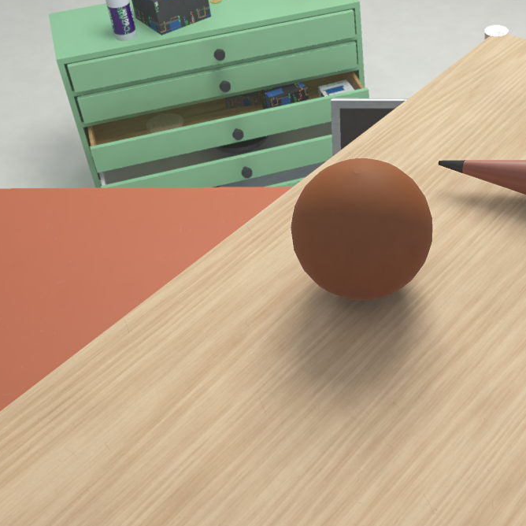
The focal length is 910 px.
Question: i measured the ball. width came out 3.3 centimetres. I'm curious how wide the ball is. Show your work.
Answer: Physical span ≈ 3.3 cm, as given
There's nothing to calculate: the width is 3.3 cm.
